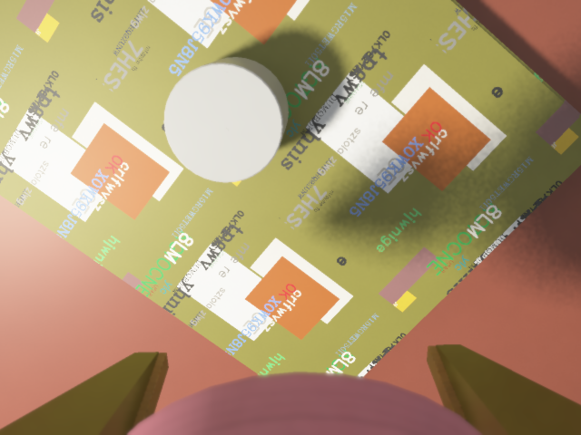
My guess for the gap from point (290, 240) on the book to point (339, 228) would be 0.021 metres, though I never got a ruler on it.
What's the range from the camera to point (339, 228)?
0.198 metres
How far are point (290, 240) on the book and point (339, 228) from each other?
0.018 metres
